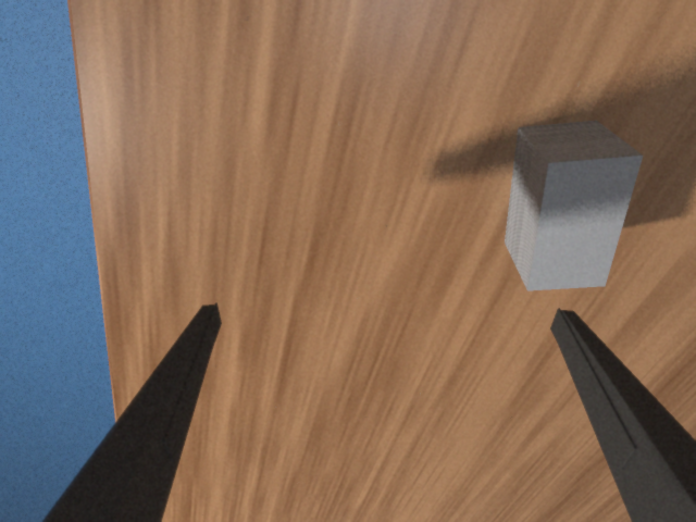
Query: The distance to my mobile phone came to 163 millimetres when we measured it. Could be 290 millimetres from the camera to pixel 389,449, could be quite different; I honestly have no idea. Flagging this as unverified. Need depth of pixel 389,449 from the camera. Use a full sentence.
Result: The range from the camera to pixel 389,449 is 257 millimetres.
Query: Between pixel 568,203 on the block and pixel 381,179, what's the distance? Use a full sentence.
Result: The vector from pixel 568,203 on the block to pixel 381,179 has a length of 62 millimetres.
